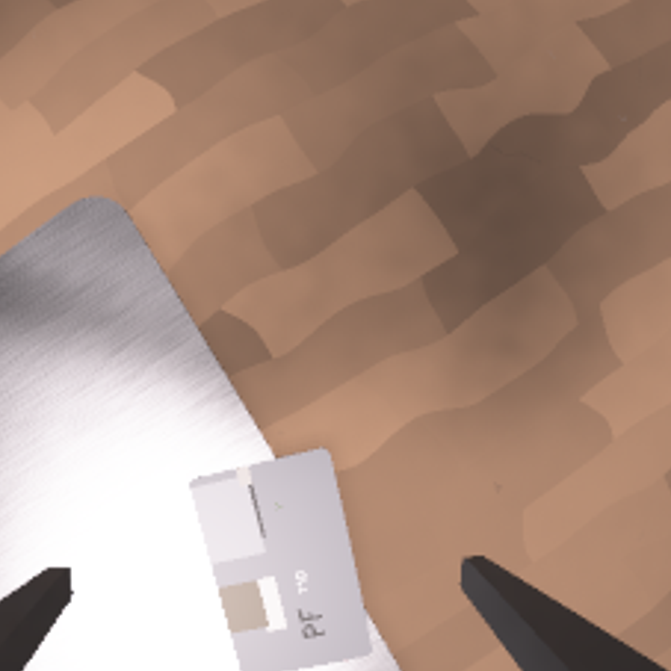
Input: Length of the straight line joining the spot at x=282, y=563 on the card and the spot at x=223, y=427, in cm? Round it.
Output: About 6 cm
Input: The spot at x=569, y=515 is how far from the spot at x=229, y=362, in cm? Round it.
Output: About 15 cm
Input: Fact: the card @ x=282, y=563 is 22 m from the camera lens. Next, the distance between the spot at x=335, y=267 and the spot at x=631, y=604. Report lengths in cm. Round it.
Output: About 19 cm
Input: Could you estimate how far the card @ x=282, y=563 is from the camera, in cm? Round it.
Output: Roughly 22 cm. The 22 m figure must have the wrong number or unit.
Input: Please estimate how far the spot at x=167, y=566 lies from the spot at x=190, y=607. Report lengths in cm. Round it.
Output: About 2 cm
